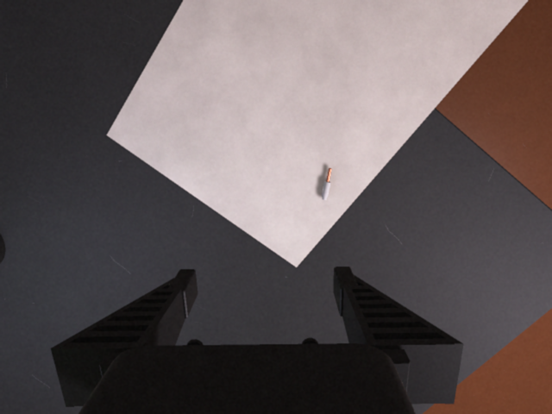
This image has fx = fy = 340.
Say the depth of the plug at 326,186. Roughly 43.3 cm from the viewpoint.
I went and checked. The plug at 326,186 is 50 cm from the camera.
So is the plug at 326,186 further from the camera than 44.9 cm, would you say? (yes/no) yes
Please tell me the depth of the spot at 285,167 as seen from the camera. 50.3 cm.
